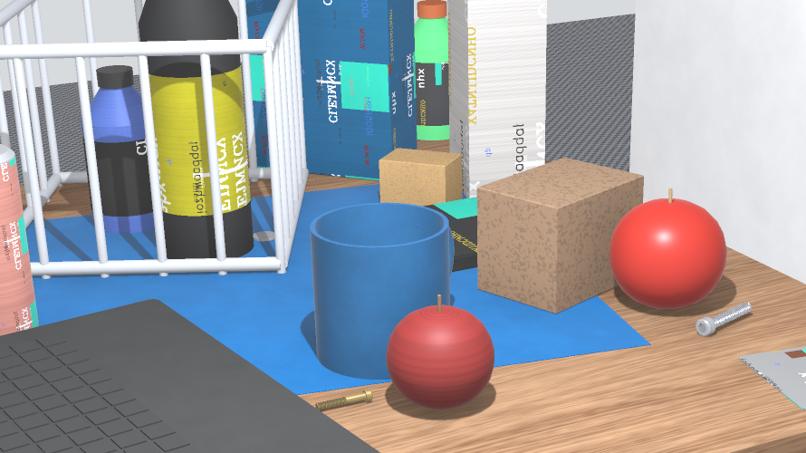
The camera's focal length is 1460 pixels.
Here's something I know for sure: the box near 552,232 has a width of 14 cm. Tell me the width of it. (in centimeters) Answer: You said it's 14 cm.
